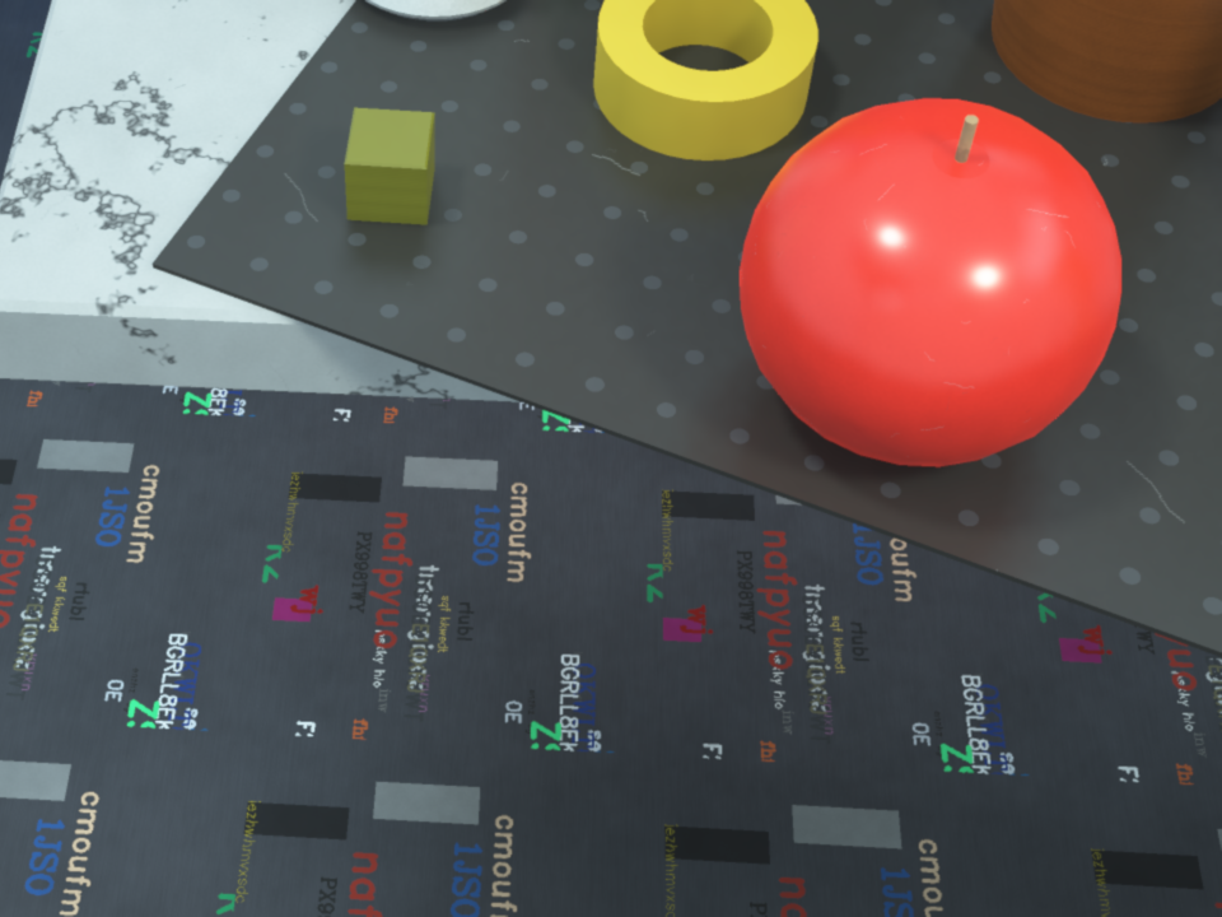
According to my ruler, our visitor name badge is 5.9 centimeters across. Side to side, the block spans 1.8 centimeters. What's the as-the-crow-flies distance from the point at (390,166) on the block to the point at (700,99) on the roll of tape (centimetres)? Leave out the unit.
6.7
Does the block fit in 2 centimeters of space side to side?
yep
